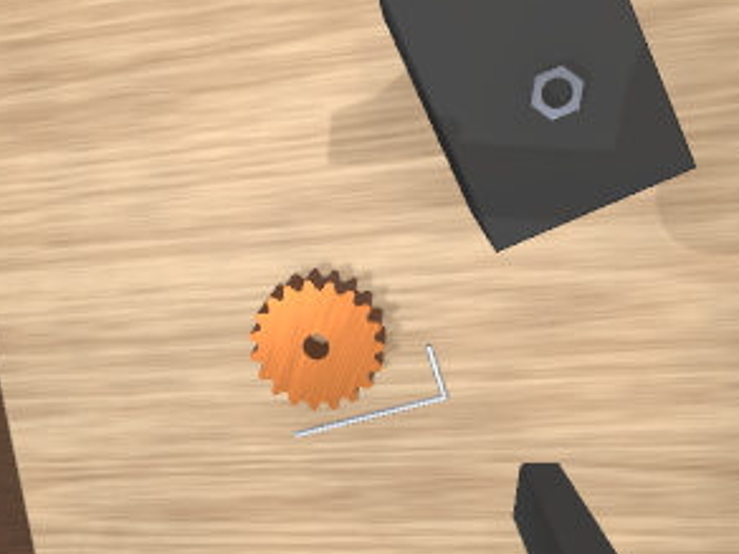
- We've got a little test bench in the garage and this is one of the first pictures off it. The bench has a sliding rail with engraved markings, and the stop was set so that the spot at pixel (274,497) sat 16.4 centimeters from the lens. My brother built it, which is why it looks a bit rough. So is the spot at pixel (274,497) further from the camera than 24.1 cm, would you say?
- No.
